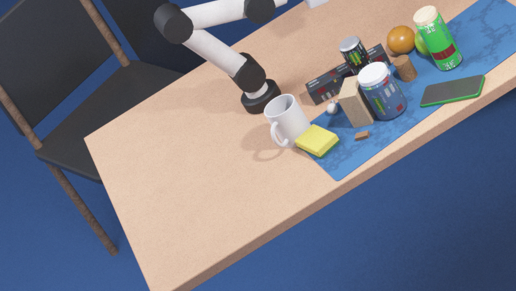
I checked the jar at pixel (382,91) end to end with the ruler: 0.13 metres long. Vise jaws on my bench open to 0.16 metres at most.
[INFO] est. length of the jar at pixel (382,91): 0.13 metres.
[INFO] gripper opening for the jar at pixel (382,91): 0.07 metres.
